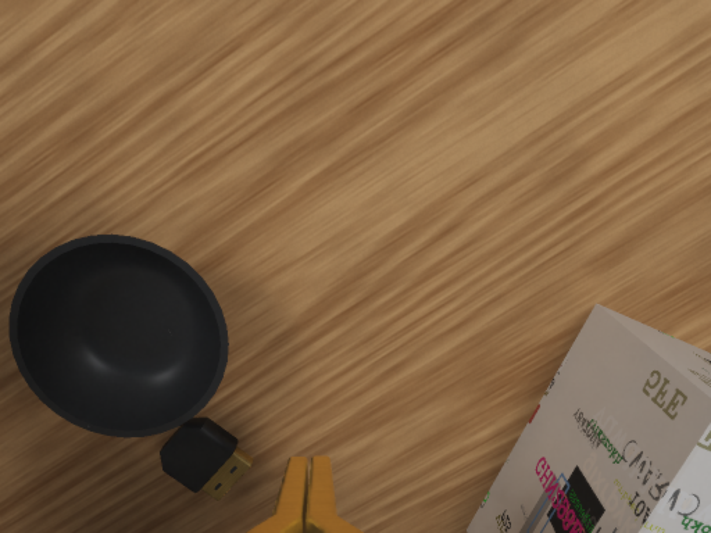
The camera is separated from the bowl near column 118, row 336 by 247 mm.
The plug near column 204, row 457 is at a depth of 254 mm.
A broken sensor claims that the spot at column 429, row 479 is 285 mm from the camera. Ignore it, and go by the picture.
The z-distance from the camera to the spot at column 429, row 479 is 270 mm.
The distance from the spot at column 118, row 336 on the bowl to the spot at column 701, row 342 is 238 mm.
